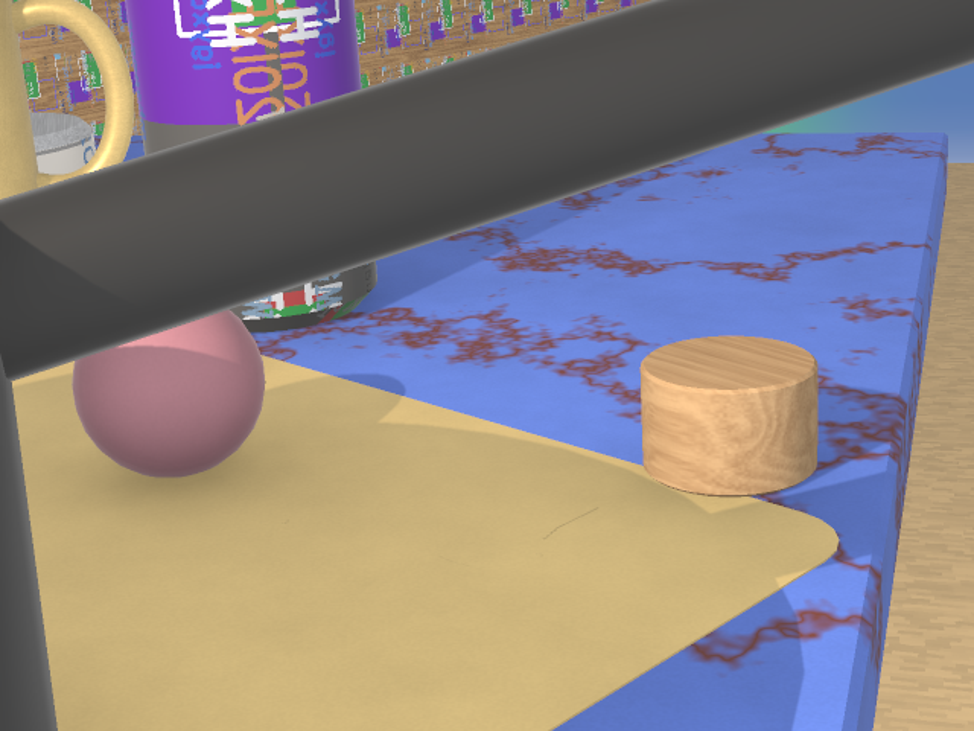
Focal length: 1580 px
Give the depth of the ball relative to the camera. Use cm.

34 cm.

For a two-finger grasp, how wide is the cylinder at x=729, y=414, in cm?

4 cm.

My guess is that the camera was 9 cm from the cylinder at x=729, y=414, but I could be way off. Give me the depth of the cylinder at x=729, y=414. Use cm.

33 cm.

